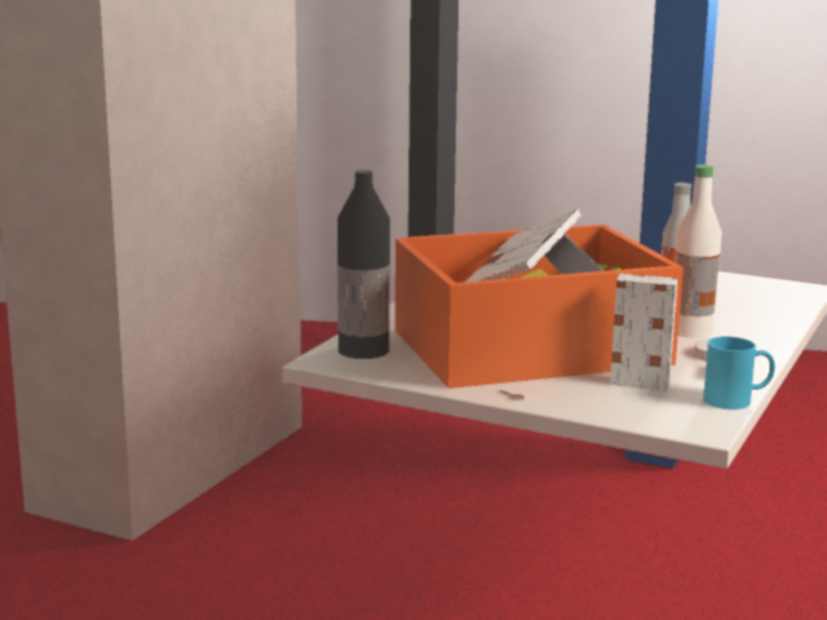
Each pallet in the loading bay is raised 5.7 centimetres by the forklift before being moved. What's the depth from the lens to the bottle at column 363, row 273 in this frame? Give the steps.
Physical size ~ 8.5 cm
Edge pixels: (337, 264), (389, 264)
Size in pixels = 389 - 337 = 52 px
Focal length ~ 1330 px
Distance = focal length * physical size / size in pixels = 1330 * 8.5 / 52 = 217.4 cm
